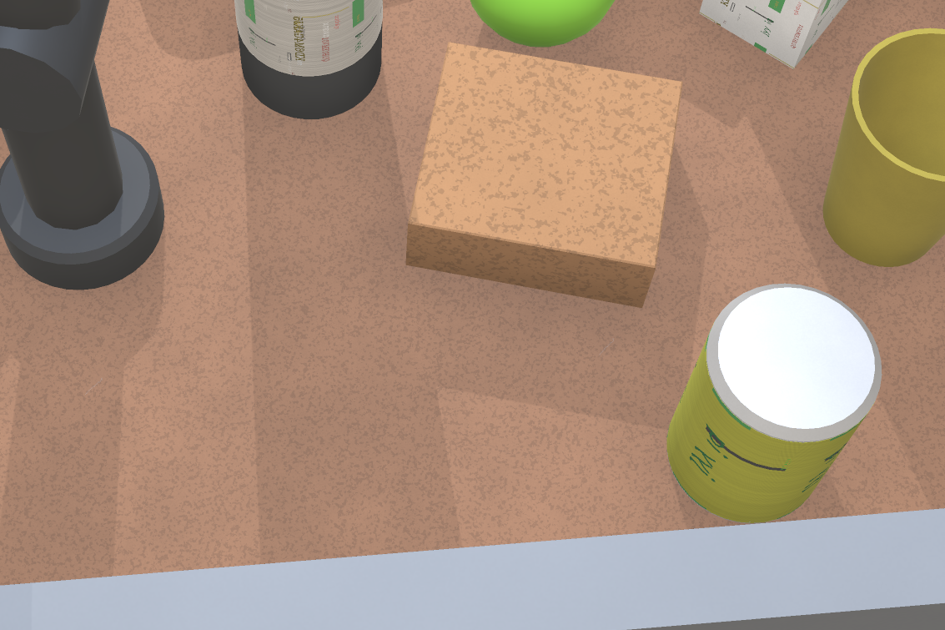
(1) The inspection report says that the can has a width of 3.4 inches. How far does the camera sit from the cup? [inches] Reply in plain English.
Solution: Measured from the camera, the cup is 39.1 inches away.
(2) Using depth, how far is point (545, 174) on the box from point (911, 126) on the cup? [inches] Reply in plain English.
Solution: Point (545, 174) on the box and point (911, 126) on the cup are 8.9 inches apart.
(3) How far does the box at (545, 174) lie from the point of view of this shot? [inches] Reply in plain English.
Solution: The depth of the box at (545, 174) is 38.2 inches.
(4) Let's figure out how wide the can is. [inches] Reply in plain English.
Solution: The can has a width of 3.4 inches.
